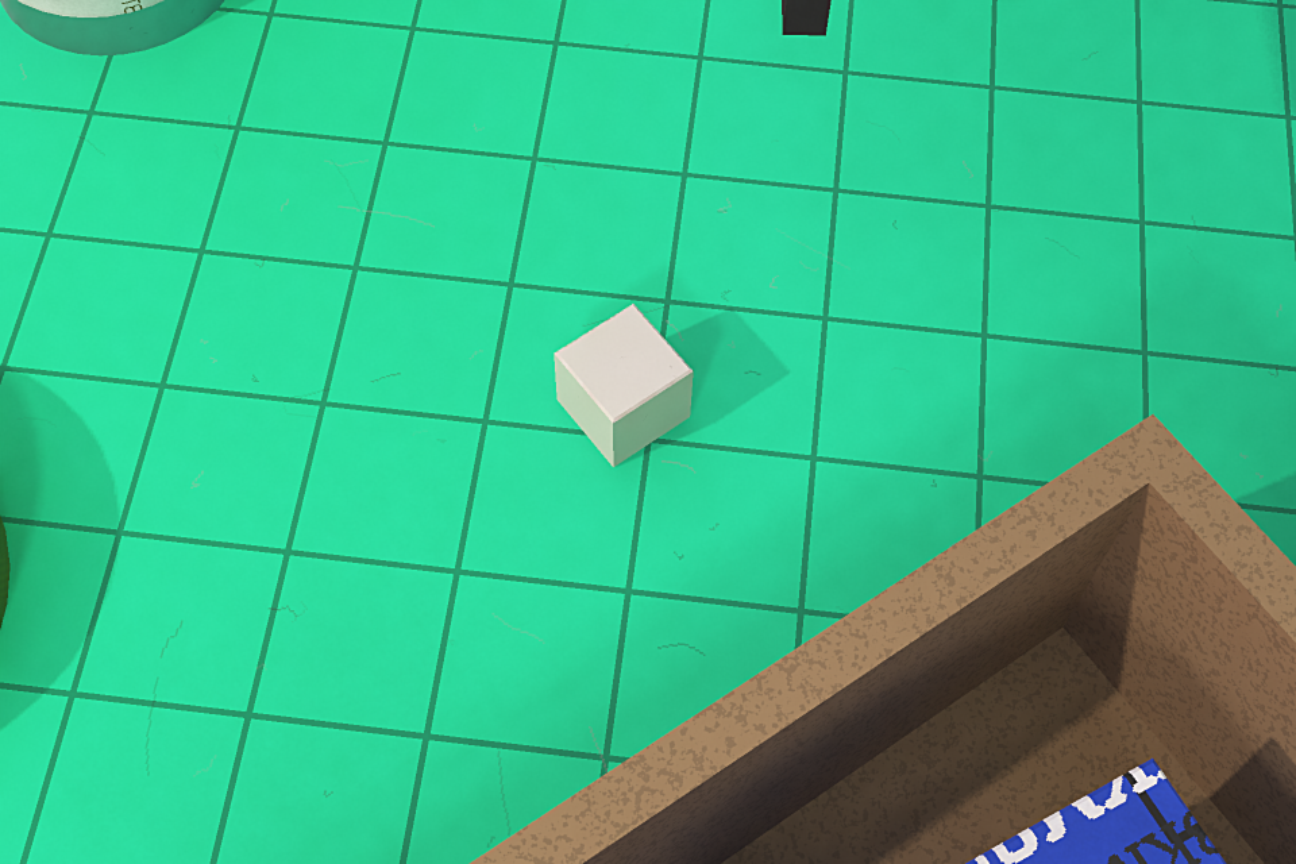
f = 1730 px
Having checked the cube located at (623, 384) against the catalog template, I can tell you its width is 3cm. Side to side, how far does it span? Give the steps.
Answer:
True size = 3.0 cm (your figure)
Answer: 3.0 cm
